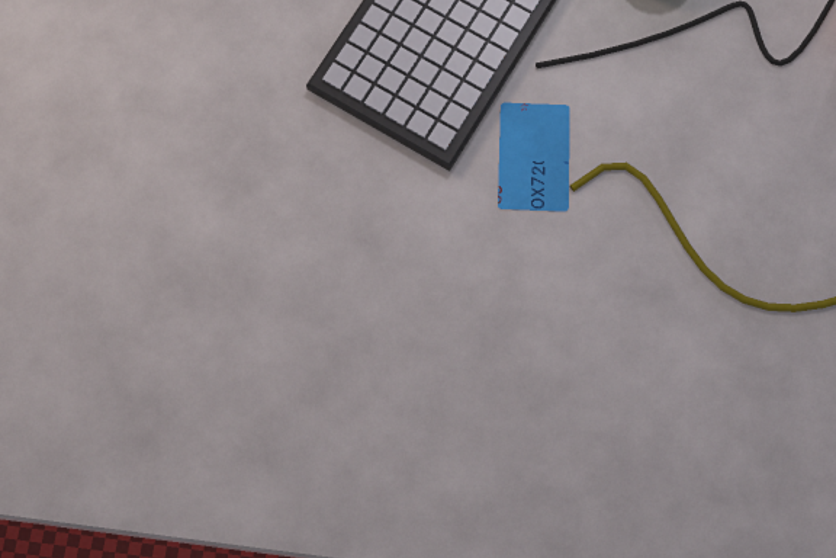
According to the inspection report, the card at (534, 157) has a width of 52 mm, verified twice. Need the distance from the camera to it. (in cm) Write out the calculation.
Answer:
Actual size = 5.2 cm (from the question)
Edges: (500, 156), (568, 158)
Size in pixels = sqrt((568 - 500)**2 + (158 - 156)**2) = 68 px
Focal length ~ 1540 px
Depth = focal length * actual size / size in pixels = 1540 * 5.2 / 68 = 117.8 cm
